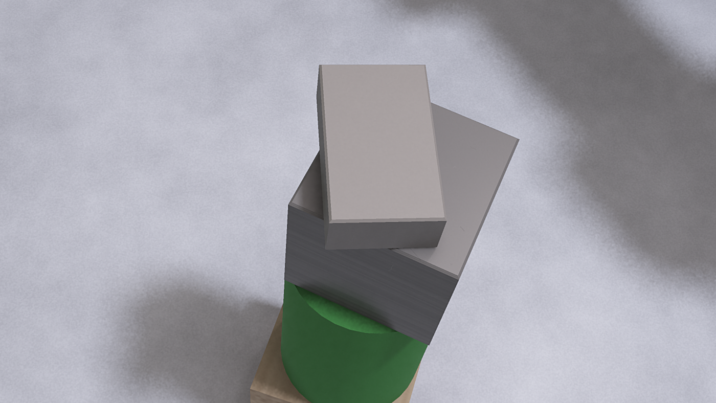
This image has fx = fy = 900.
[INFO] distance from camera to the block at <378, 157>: 19cm
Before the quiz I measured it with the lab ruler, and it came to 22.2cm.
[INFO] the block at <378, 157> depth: 22.2cm
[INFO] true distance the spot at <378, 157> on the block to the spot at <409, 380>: 13.7cm
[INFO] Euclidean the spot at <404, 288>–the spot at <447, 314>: 19cm
